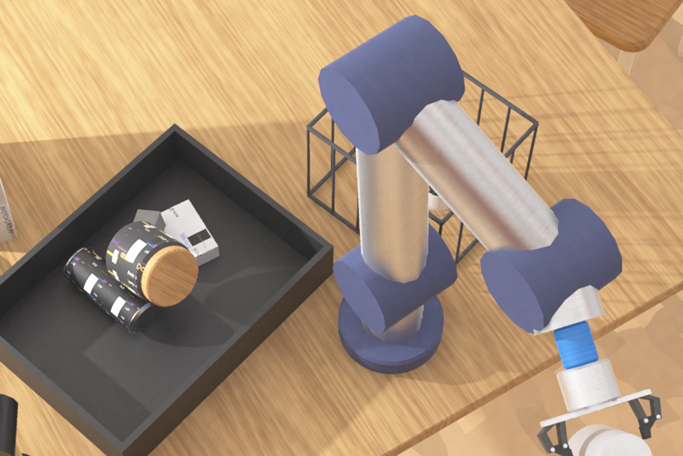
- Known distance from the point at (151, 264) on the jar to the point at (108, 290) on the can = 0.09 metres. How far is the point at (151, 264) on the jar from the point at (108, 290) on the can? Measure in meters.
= 0.09
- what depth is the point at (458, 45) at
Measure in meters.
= 1.82
